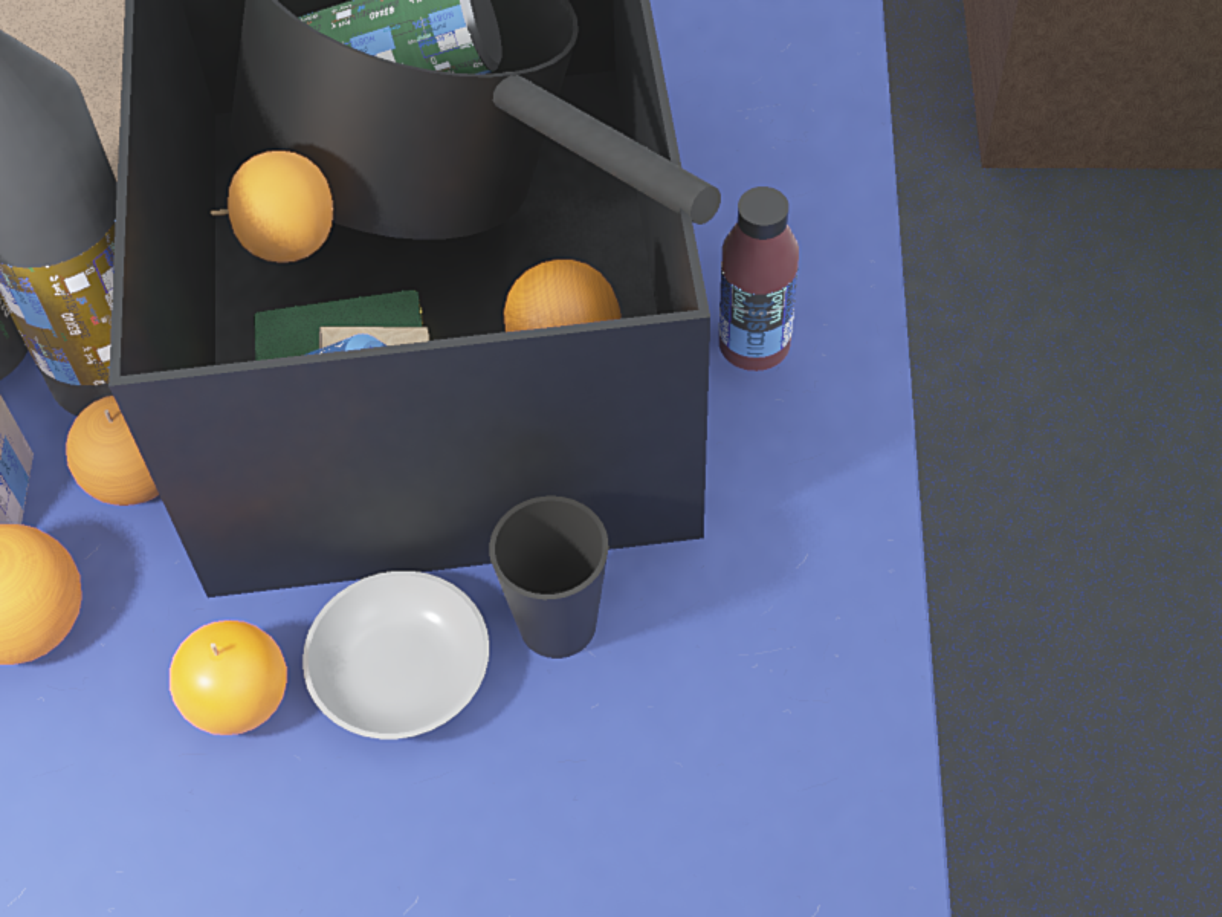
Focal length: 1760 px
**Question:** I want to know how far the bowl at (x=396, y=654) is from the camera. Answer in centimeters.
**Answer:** 102.4

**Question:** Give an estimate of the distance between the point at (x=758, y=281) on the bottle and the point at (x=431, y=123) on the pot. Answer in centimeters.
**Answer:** 21.5

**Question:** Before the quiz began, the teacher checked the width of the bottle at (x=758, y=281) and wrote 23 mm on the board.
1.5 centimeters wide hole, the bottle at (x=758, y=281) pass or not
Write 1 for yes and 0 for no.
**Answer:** 0

